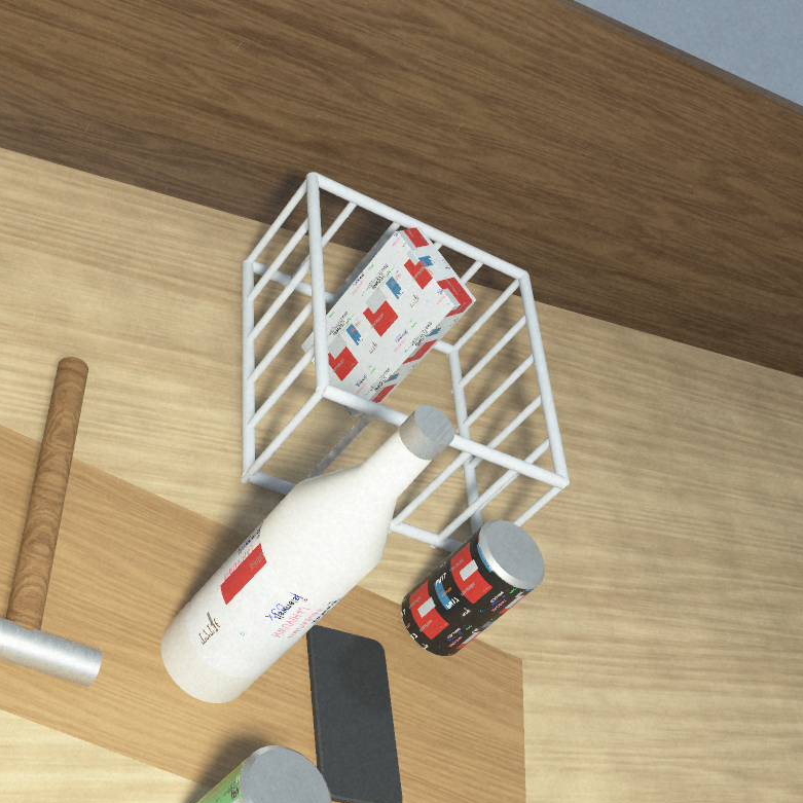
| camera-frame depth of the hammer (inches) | 38.5 |
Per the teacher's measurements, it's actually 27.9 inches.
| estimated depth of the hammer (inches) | 27.9 |
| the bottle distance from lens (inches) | 25.9 |
